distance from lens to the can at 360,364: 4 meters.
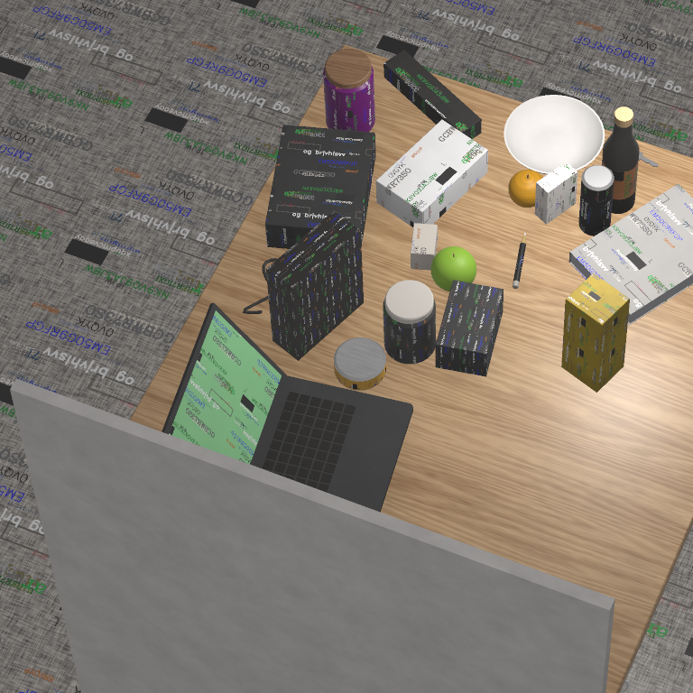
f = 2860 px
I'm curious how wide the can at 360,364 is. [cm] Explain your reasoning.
Distance ≈ 400.0 cm, as given
Edges: (334, 364), (385, 364)
Size in pixels = 385 − 334 = 51 px
Physical size = distance × size in pixels / focal length = 400.0 × 51 / 2860 = 7.1 cm
